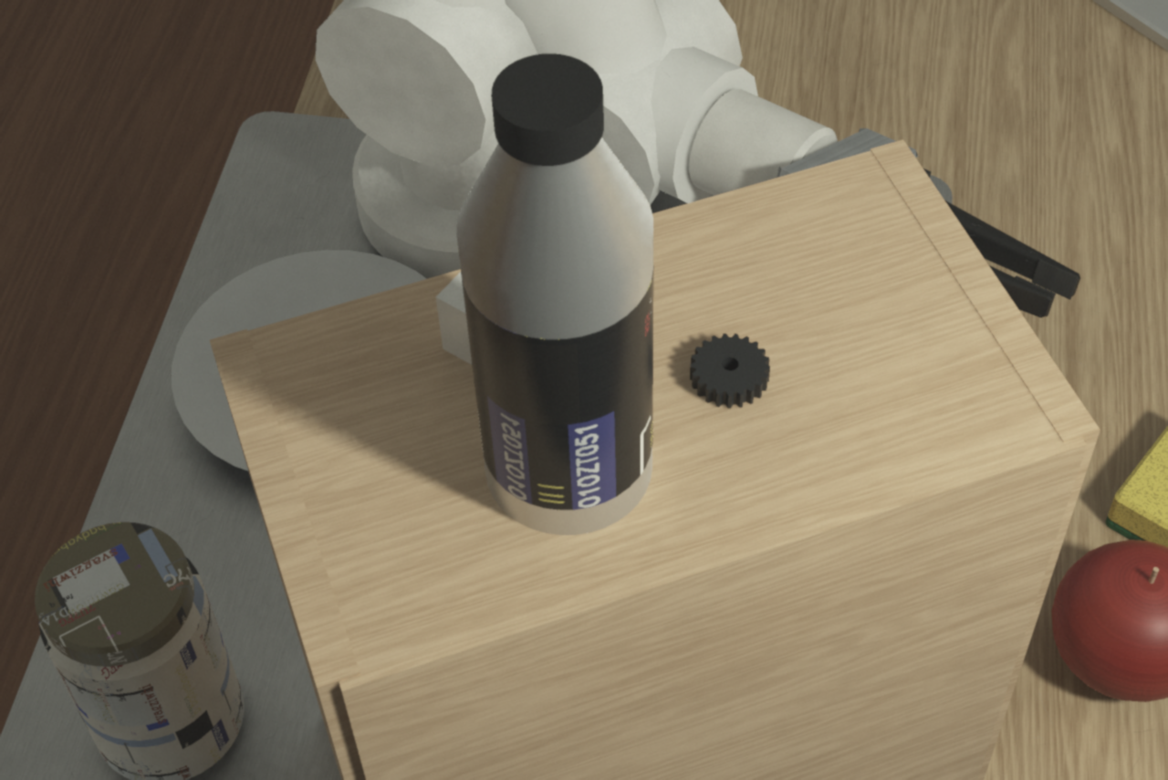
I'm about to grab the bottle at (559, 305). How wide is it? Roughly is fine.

6 centimetres

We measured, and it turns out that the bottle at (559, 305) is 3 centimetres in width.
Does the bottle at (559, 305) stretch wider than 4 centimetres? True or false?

false

